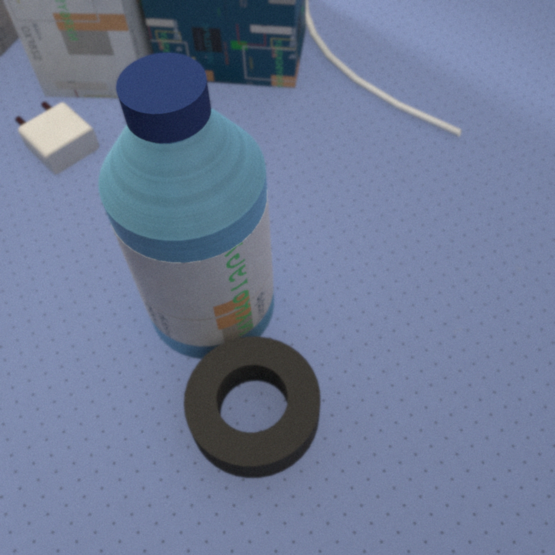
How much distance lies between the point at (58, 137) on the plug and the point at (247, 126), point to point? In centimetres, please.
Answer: 11.5 centimetres
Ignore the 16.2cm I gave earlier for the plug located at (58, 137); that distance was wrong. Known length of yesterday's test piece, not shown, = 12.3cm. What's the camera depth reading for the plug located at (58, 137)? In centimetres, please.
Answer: 37.1 centimetres
